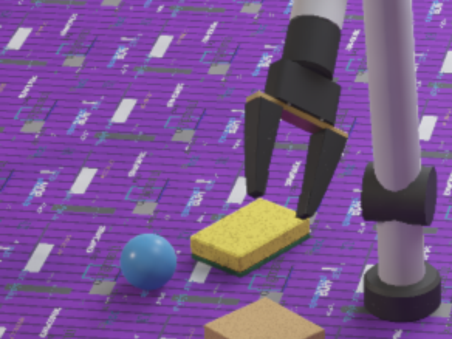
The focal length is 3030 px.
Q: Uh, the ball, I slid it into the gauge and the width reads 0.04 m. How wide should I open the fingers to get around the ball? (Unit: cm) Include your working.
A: True size = 4.0 cm (given)
There's nothing to calculate: the width is 4.0 cm.
